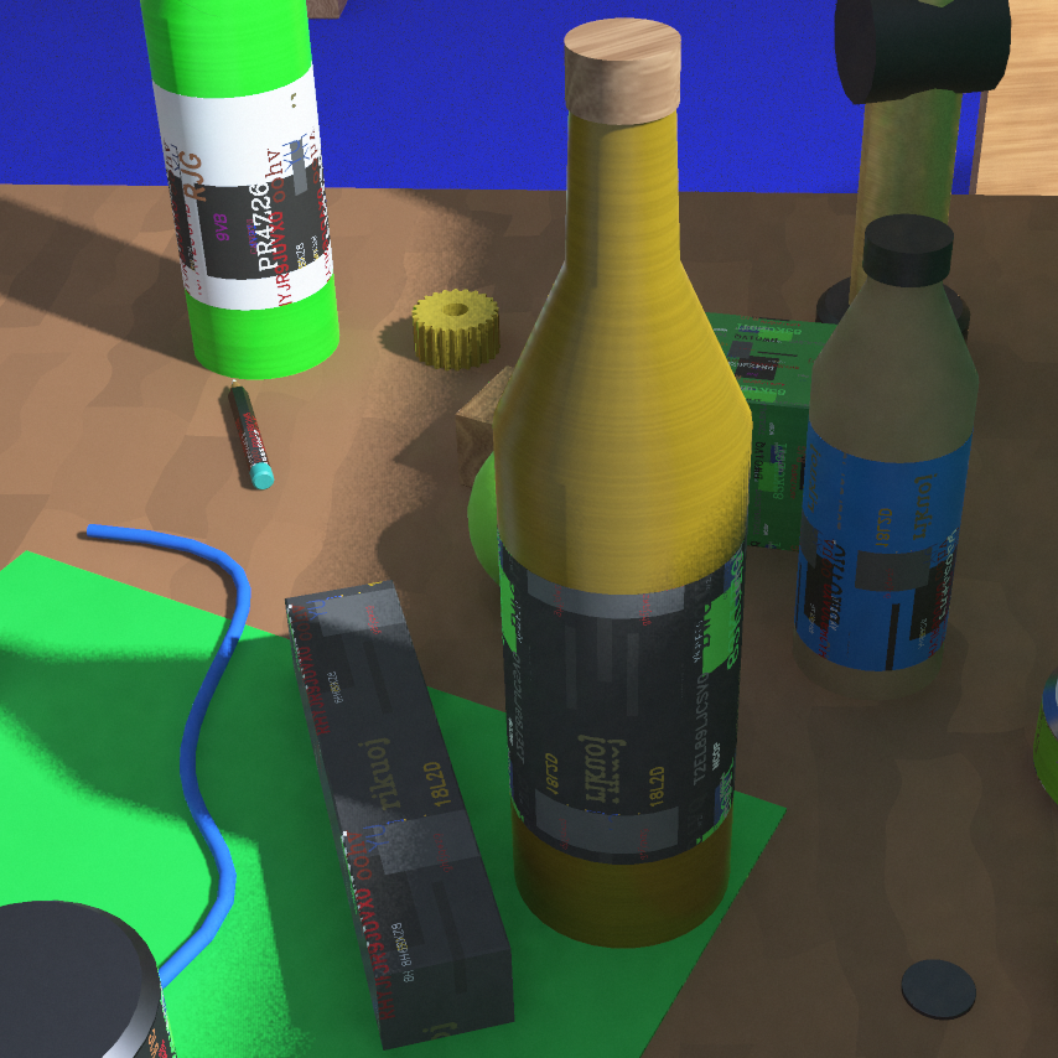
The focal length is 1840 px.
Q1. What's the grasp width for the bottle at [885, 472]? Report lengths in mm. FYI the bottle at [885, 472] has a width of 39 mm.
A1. 39 mm

